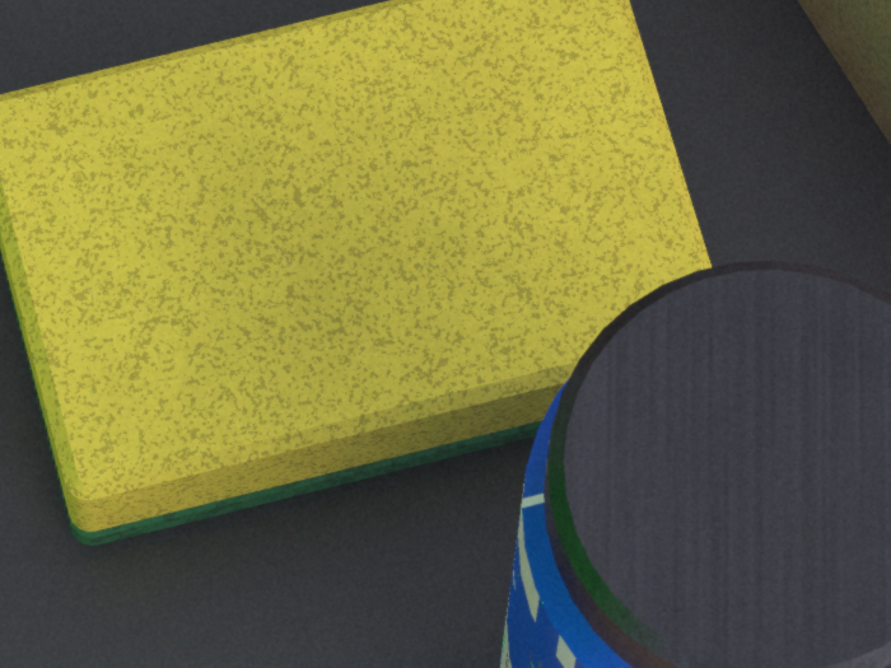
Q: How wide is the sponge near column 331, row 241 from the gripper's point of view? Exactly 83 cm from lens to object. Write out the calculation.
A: Depth ~ 83.0 cm (as stated)
Opposite edges: (296, 23), (406, 468)
Span in pixels = sqrt((406 - 296)**2 + (468 - 23)**2) = 458 px
Focal length ~ 5350 px
Actual span = depth * span in pixels / focal length = 83.0 * 458 / 5350 = 7.1 cm
